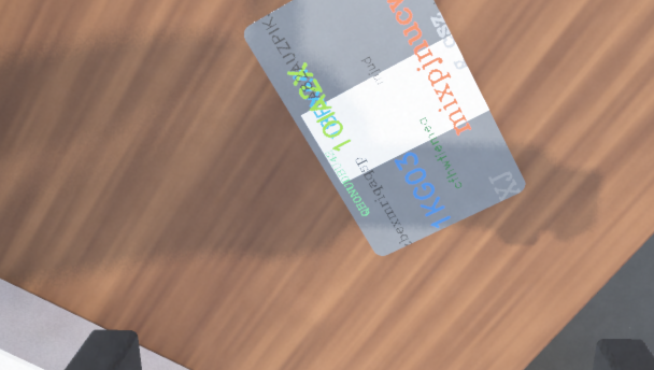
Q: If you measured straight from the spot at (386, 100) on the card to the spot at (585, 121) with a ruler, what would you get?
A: 0.061 m
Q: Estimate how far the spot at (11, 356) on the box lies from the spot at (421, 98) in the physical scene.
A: 0.15 m
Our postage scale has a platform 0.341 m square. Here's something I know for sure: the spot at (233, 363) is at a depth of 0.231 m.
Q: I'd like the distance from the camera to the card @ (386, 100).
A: 0.188 m
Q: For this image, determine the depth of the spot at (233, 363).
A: 0.231 m
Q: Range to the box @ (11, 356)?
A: 0.201 m
